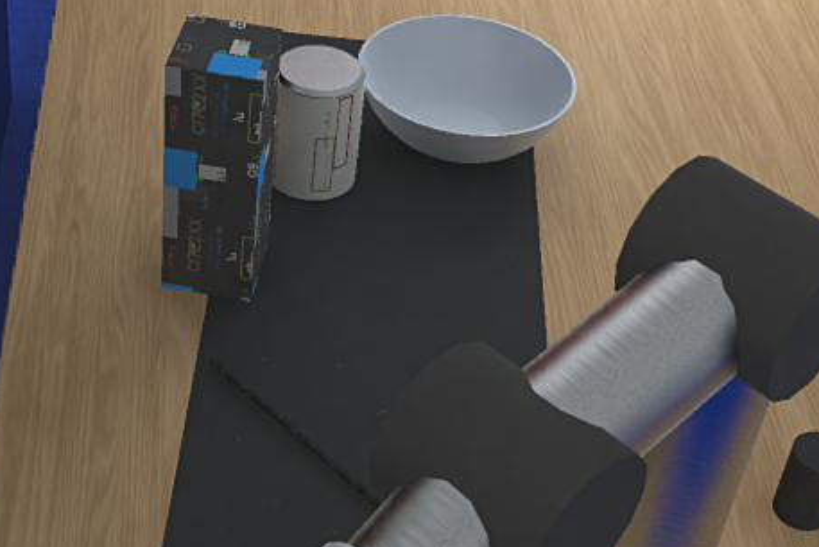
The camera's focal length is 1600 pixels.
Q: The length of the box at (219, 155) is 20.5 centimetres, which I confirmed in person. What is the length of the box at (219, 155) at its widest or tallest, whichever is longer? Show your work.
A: True span = 20.5 cm (from the question)
No estimate is needed, so the answer is 20.5 cm.
